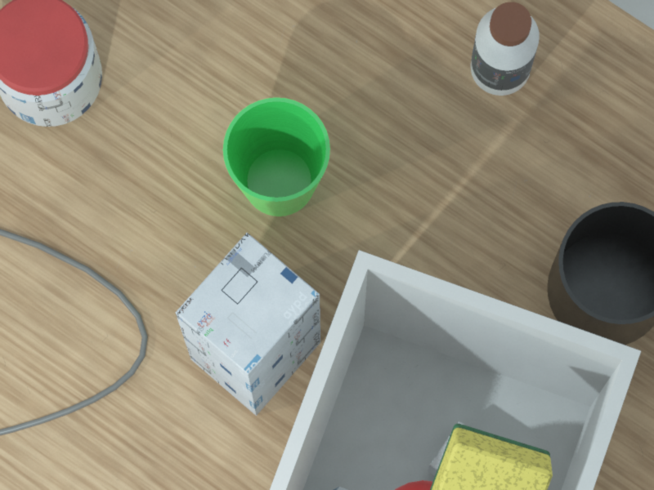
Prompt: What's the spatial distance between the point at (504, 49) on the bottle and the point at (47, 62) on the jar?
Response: approximately 33 cm

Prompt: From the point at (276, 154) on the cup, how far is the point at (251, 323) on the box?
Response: approximately 26 cm

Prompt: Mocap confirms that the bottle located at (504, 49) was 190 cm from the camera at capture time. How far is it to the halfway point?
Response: 95 cm

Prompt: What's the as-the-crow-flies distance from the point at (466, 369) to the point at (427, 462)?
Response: approximately 8 cm

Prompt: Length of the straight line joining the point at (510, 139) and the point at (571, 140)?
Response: approximately 5 cm

